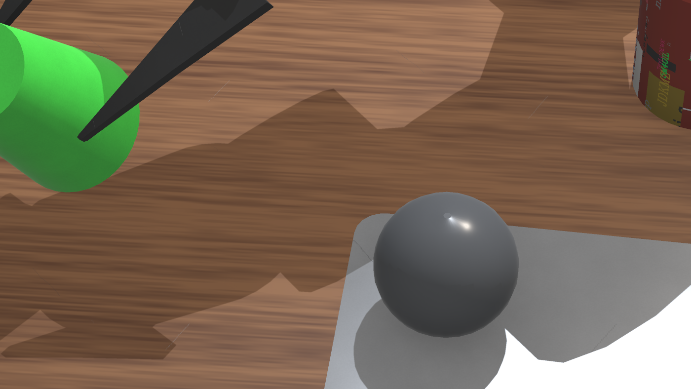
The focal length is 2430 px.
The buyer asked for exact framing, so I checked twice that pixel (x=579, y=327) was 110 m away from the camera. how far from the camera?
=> 110 m can't be right. It looks like about 113.2 centimeters.
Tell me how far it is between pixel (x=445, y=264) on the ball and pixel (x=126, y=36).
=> 27.1 centimeters
